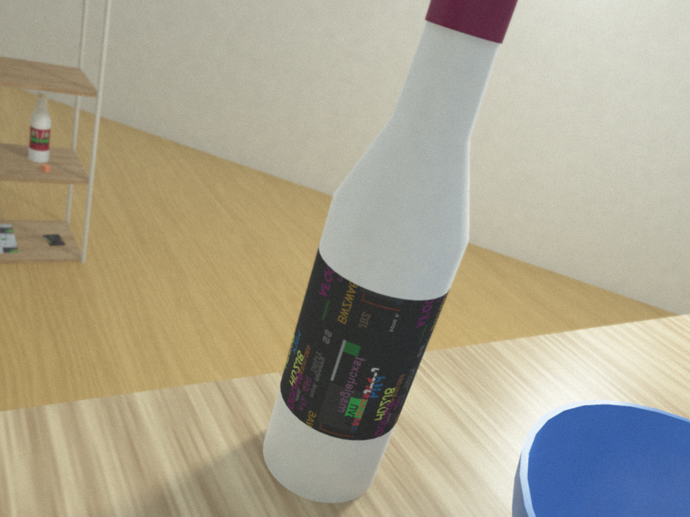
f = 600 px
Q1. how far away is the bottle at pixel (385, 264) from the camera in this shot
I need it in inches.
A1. 9.1 inches

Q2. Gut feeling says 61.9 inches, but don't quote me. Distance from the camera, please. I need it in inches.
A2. 9.1 inches

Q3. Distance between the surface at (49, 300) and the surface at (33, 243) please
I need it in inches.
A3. 13.7 inches

